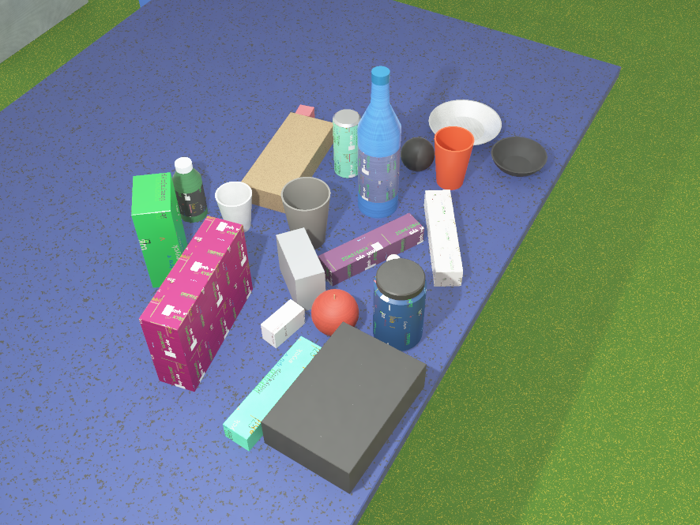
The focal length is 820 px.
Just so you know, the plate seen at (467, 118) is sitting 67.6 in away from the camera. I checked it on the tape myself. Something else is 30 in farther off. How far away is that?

97.6 in

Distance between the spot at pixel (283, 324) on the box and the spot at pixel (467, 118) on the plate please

26.3 in

